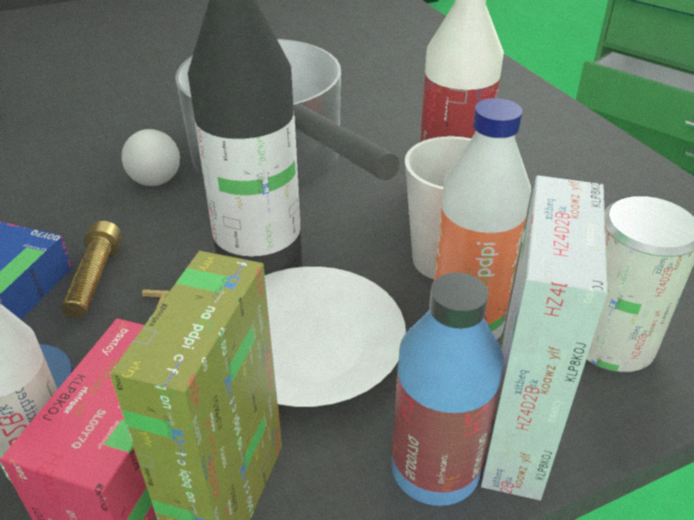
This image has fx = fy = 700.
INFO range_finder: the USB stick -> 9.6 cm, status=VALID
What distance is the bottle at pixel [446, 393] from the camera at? ~37.7 cm
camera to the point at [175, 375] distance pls ~31.4 cm
